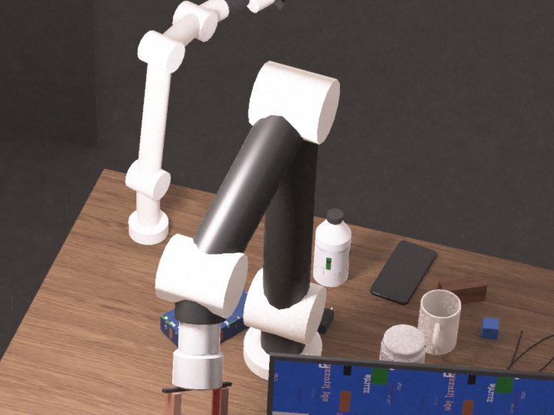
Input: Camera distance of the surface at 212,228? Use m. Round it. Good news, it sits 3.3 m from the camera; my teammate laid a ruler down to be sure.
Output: 3.3
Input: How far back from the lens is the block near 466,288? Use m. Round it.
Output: 3.9
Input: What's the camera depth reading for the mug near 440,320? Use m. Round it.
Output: 3.7
